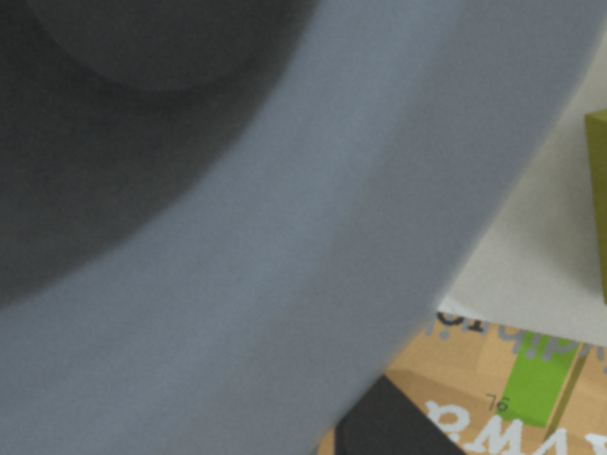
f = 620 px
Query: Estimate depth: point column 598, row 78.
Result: 107 mm
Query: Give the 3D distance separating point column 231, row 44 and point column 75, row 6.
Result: 26 mm
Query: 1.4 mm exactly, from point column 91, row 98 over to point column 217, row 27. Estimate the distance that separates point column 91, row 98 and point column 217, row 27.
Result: I think there's been a mix-up: it looks like 24 mm, not 1.4 mm.
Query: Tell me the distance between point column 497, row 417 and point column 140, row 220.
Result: 105 mm
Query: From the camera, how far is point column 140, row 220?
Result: 47 mm
